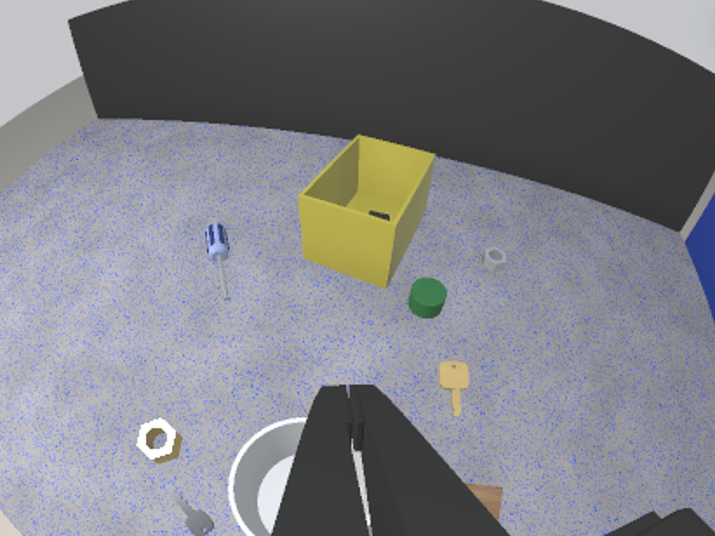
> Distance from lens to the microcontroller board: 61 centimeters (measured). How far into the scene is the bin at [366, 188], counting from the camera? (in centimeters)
~48.2 centimeters
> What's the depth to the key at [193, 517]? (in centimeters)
~21.6 centimeters
